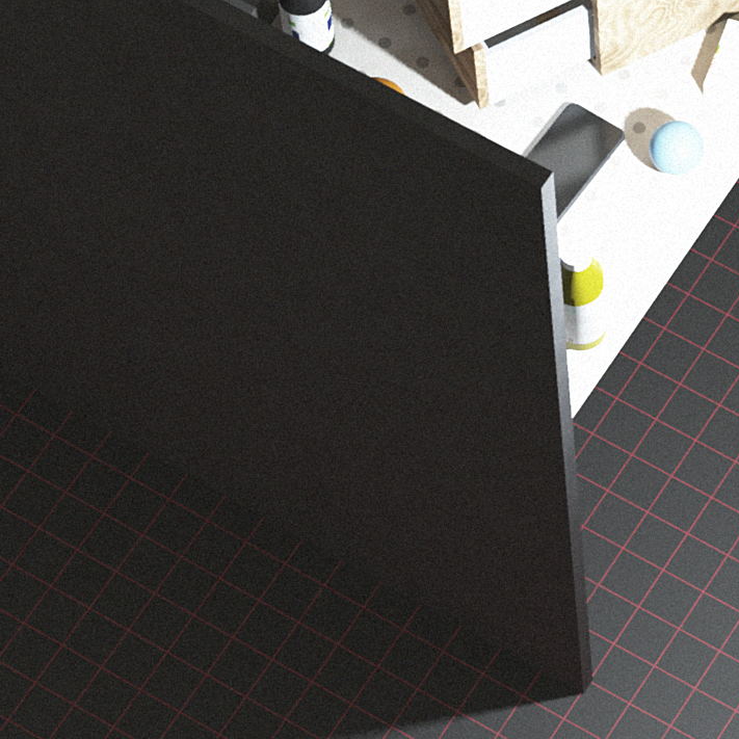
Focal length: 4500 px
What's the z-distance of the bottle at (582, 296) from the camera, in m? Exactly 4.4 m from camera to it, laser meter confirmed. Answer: 4.4 m.
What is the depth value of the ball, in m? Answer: 4.54 m.
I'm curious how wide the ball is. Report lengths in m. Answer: 0.06 m.
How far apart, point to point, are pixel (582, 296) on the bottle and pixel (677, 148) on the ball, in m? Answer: 0.23 m.
